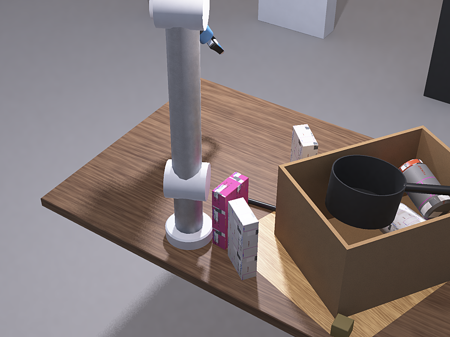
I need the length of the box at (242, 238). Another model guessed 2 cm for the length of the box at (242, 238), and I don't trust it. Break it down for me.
Depth ≈ 165.6 cm
Edge pixels: (242, 279), (243, 198)
Apparent size = √((243 − 242)² + (279 − 198)²) = 81 px
Focal length ≈ 720 px
Real size = depth × apparent size ÷ focal length = 165.6 × 81 ÷ 720 = 18.6 cm
